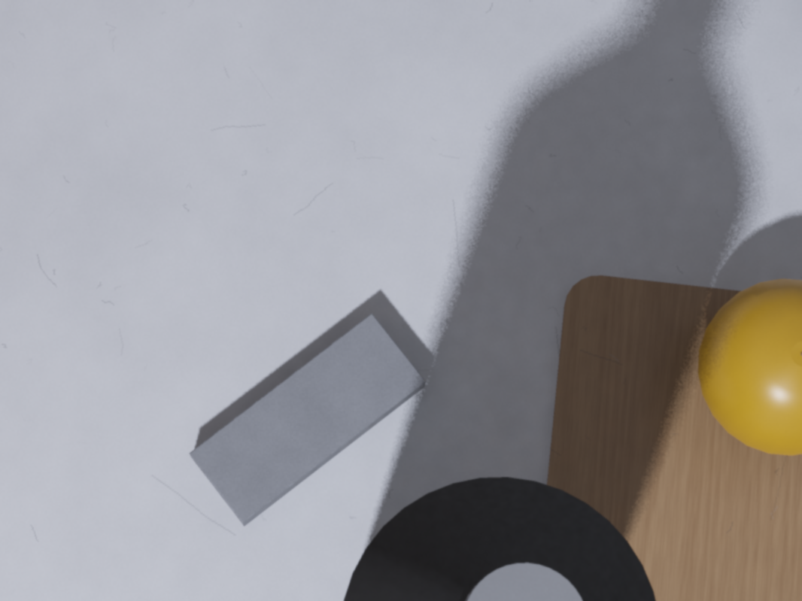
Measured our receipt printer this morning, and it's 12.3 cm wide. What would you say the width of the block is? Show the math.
Distance from the camera ≈ 84.4 cm
Endpoints: (280, 383), (335, 455)
Size in pixels = √((335 - 280)² + (455 - 383)²) = 91 px
Focal length ≈ 2250 px
Real size = distance from the camera × size in pixels / focal length = 84.4 × 91 / 2250 = 3.4 cm
